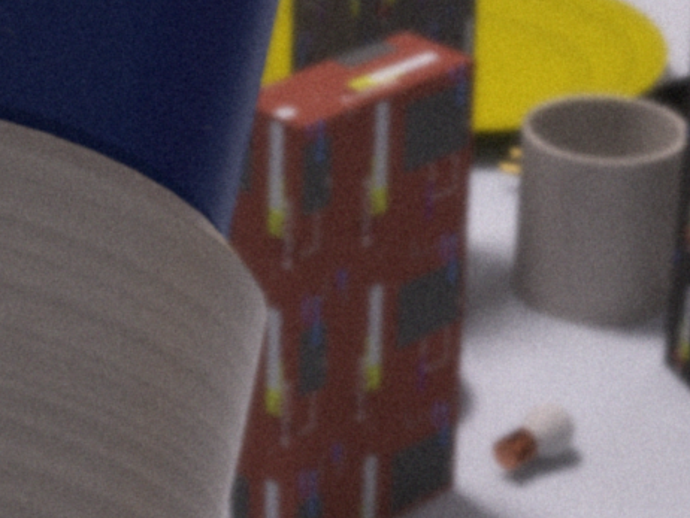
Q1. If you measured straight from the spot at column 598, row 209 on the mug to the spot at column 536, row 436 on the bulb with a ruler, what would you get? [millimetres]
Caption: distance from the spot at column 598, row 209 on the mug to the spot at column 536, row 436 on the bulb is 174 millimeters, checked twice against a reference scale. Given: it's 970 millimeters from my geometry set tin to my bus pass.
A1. 174 millimeters

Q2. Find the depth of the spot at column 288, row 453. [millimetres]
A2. 1257 millimeters

